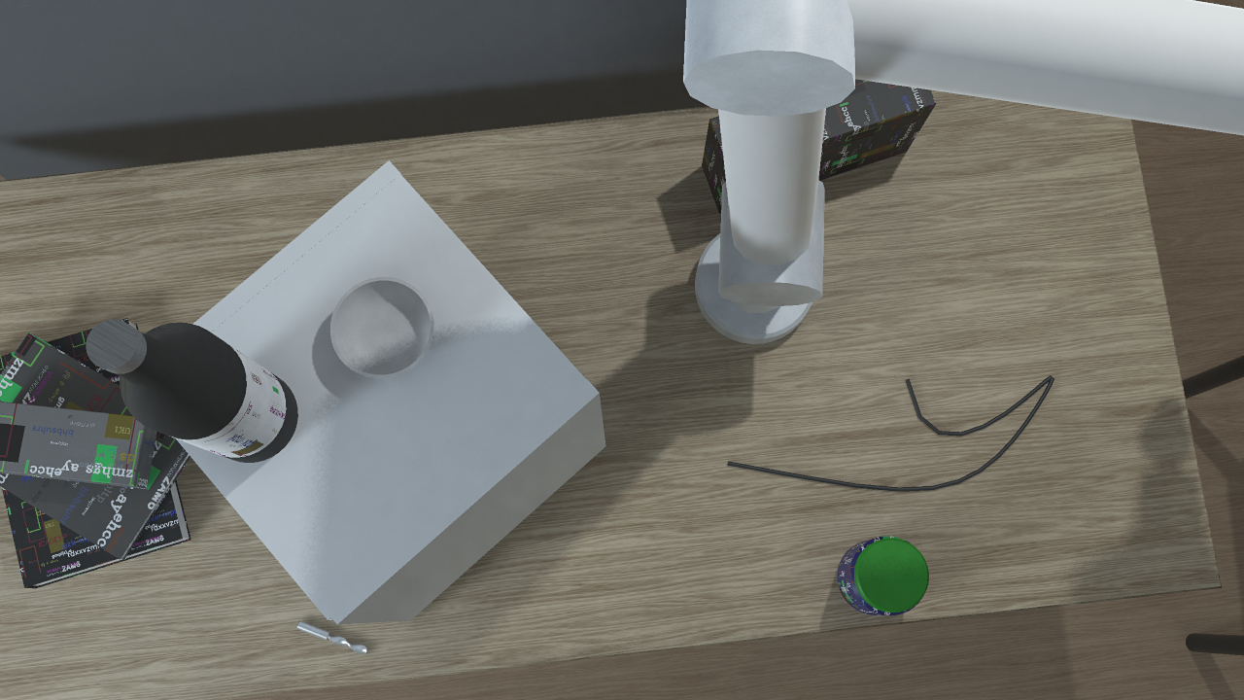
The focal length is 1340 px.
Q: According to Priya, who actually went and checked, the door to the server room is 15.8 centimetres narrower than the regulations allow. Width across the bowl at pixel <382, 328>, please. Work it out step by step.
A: Distance ≈ 108.2 cm
Edges: (330, 327), (433, 327)
Span in pixels = 433 - 330 = 103 px
True span = distance * span in pixels / focal length = 108.2 * 103 / 1340 = 8.3 cm
